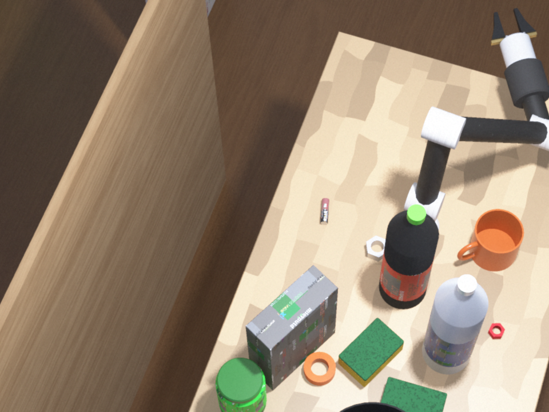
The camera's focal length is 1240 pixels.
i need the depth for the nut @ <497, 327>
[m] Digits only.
2.24
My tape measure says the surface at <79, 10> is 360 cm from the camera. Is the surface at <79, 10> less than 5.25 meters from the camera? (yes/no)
yes
